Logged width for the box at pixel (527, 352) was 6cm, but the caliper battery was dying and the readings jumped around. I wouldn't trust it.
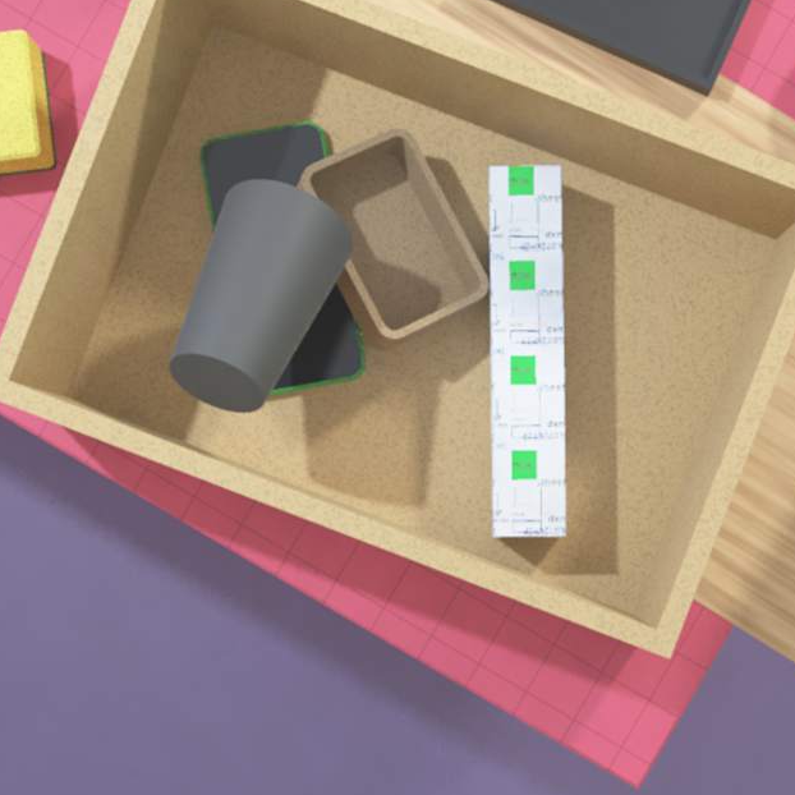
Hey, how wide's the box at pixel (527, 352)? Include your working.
Distance from the camera ≈ 85.3 cm
Edge pixels: (492, 351), (563, 350)
Size in the image = √((563 − 492)² + (351 − 350)²) = 71 px
Focal length ≈ 1520 px
True size = distance from the camera × size in the image ÷ focal length = 85.3 × 71 ÷ 1520 = 4.0 cm
